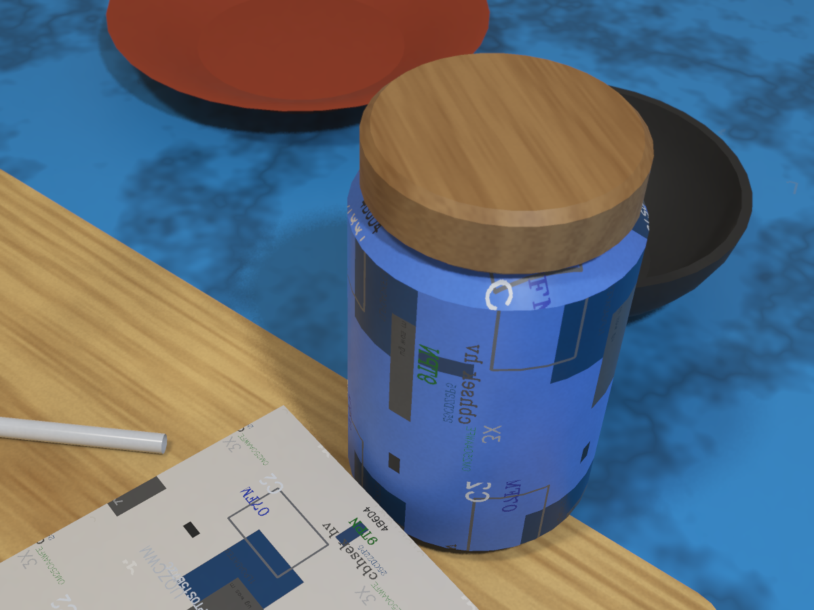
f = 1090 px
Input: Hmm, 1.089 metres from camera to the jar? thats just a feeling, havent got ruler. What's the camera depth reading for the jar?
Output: 0.202 metres
